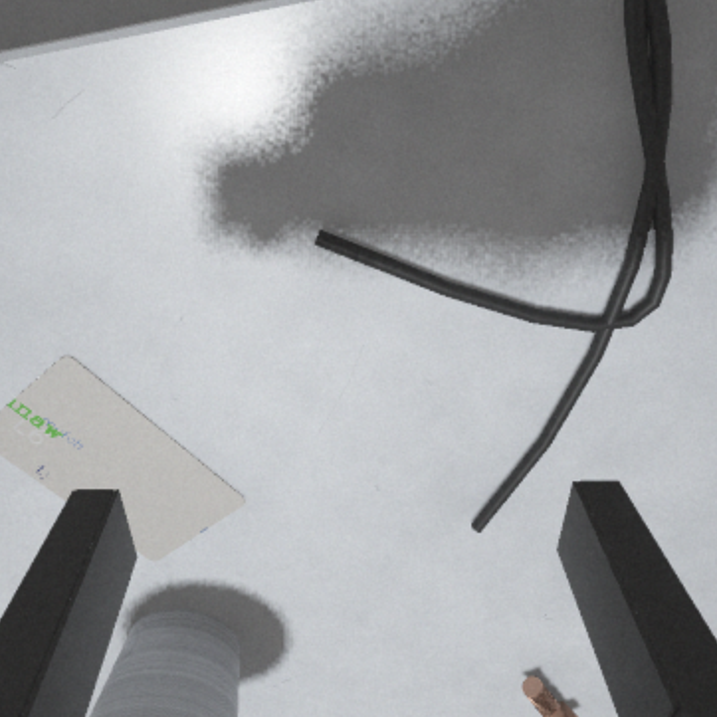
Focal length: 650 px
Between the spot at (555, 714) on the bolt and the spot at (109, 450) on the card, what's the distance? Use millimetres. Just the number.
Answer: 235
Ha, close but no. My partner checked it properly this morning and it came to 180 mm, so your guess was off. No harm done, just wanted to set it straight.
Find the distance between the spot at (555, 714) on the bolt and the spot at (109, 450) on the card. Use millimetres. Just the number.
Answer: 180
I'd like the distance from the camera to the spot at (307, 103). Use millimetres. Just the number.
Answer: 131
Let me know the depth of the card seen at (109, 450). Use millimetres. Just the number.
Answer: 177
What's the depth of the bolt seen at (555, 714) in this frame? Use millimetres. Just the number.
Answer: 231
